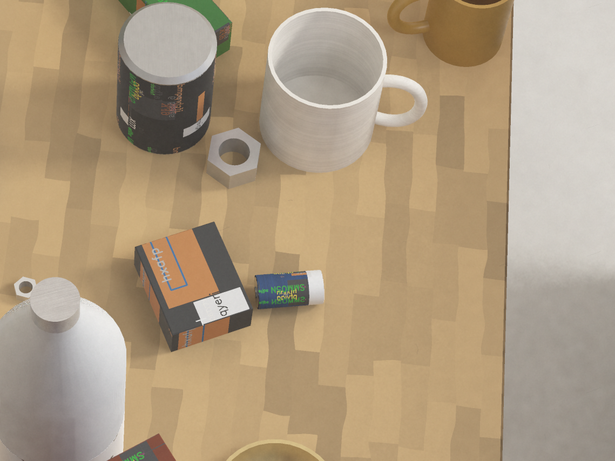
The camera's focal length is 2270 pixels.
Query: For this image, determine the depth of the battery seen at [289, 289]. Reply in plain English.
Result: Seen from the camera, the battery seen at [289, 289] lies at a depth of 170 centimetres.
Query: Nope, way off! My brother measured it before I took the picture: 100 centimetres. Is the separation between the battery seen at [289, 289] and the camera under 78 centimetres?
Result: No
